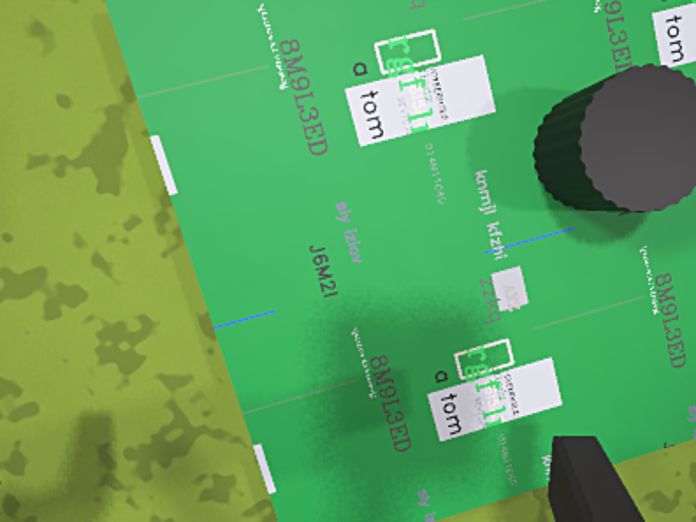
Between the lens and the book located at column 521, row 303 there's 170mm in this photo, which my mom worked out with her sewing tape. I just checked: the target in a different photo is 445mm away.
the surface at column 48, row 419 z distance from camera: 192mm.
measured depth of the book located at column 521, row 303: 170mm.
